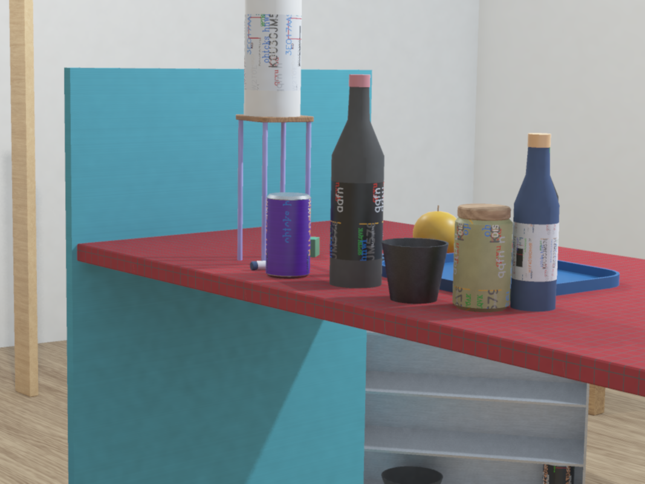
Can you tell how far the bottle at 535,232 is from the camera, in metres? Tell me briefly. The distance between the lens and the bottle at 535,232 is 1.75 m.
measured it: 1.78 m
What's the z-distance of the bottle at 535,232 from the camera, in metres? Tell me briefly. The bottle at 535,232 sits 1.78 m from the camera.
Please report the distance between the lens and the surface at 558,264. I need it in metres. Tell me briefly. The distance from the camera to the surface at 558,264 is 2.13 m.
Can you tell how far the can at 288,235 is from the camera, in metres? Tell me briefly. The distance from the camera to the can at 288,235 is 2.01 m.
